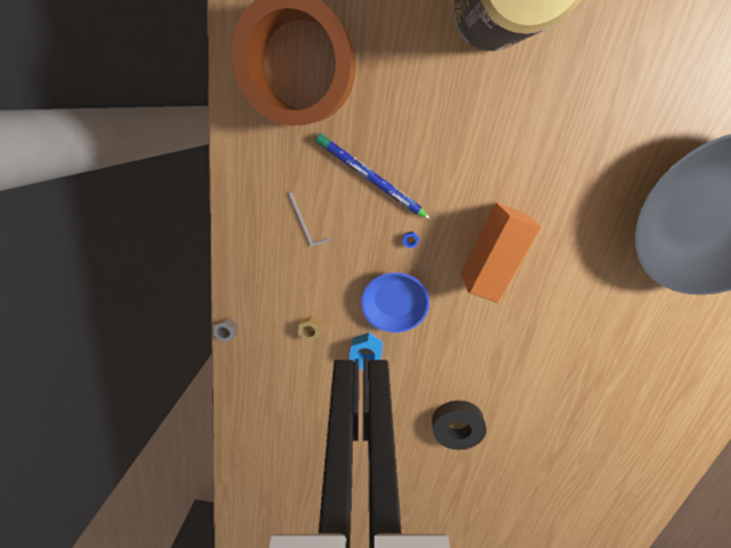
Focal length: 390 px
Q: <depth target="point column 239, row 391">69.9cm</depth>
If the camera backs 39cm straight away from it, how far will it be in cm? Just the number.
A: 108.9
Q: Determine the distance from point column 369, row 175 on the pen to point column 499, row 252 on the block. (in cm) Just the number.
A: 19.7
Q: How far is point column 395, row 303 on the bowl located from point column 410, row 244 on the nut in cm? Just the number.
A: 9.9
